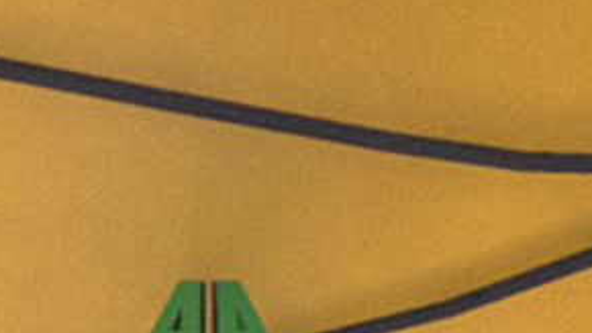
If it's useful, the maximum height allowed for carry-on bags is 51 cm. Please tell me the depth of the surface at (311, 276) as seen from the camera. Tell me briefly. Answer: Looks like 13.6 cm.
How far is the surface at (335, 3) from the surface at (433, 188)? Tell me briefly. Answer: That's roughly 4.1 cm.
